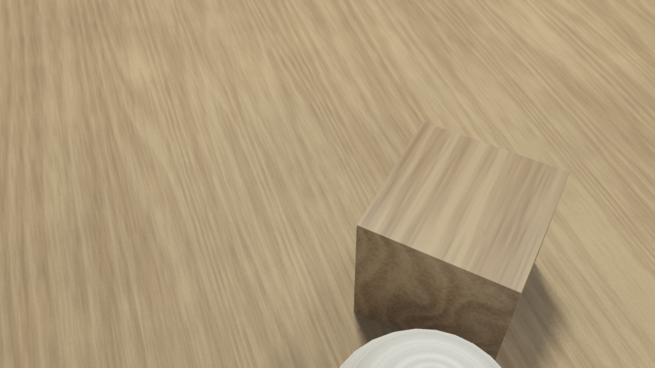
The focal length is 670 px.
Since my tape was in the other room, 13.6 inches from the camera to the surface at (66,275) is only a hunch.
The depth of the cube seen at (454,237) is 7.6 inches.
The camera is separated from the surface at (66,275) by 9.7 inches.
